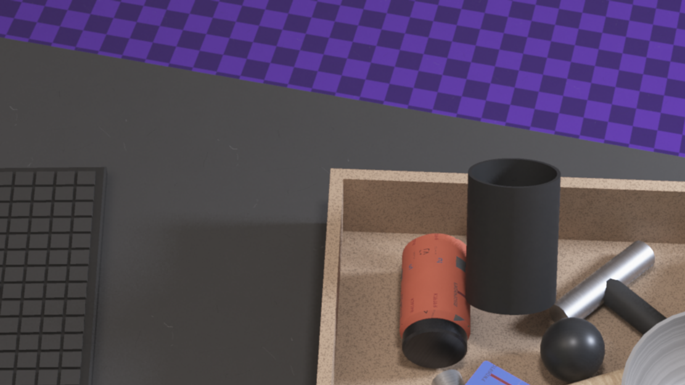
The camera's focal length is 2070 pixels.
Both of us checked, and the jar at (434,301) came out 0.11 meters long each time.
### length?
0.11 meters

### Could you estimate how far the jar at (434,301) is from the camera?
1.63 meters

